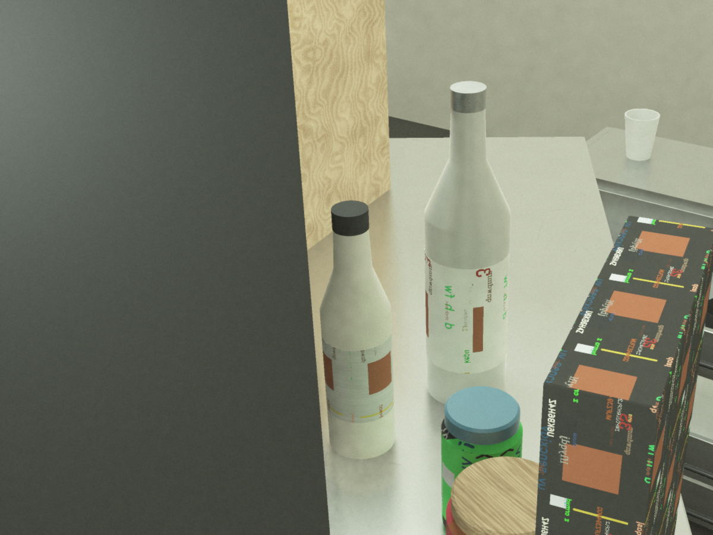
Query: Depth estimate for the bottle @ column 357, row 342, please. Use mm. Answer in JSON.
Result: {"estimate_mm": 825}
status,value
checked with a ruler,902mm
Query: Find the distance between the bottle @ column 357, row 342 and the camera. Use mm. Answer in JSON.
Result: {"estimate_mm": 902}
